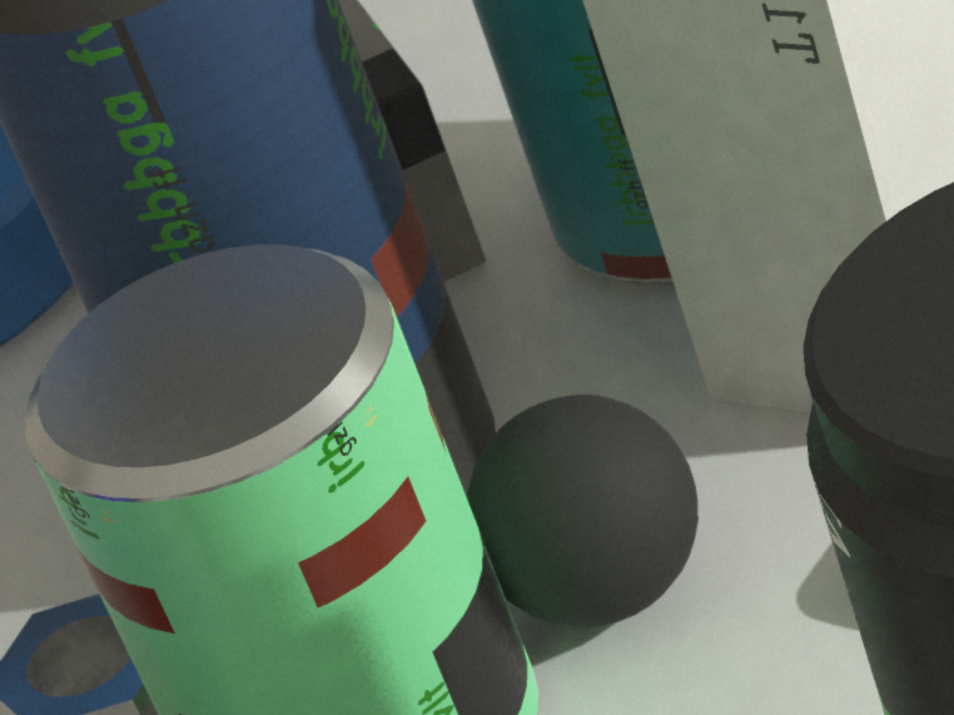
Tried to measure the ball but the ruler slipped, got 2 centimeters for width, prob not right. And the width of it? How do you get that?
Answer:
Distance from the camera ≈ 71.0 cm
Edge pixels: (486, 548), (690, 469)
Size in the image = √((690 - 486)² + (548 - 469)²) = 219 px
Focal length ≈ 3420 px
Real size = distance from the camera × size in the image / focal length = 71.0 × 219 / 3420 = 4.5 cm
